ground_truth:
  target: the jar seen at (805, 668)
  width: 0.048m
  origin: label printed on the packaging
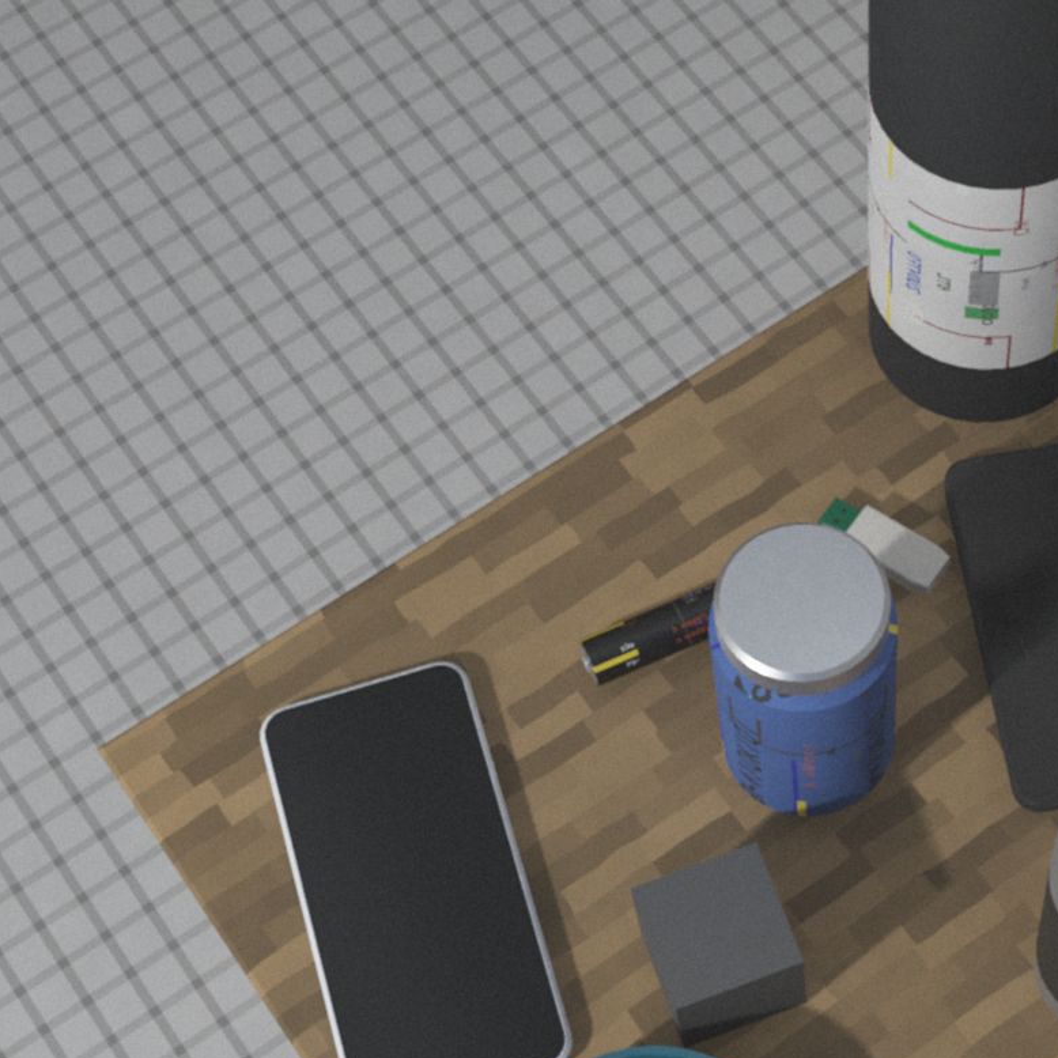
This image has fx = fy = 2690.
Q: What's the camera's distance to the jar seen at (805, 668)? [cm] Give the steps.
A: Real size = 4.8 cm (given)
Endpoints: (714, 669), (895, 669)
Size in pixels = 895 - 714 = 181 px
Distance from the camera = focal length * real size / size in pixels = 2690 * 4.8 / 181 = 71.3 cm
